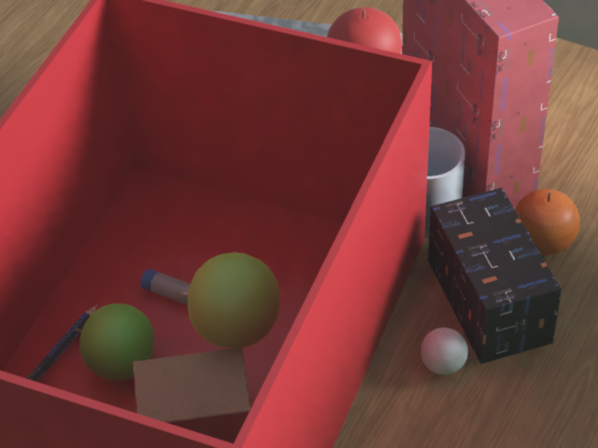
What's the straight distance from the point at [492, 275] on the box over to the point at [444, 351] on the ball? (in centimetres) 7.5
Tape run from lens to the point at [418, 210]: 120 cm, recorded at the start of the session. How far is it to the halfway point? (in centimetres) 60
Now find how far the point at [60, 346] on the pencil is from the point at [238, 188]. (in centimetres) 22.6
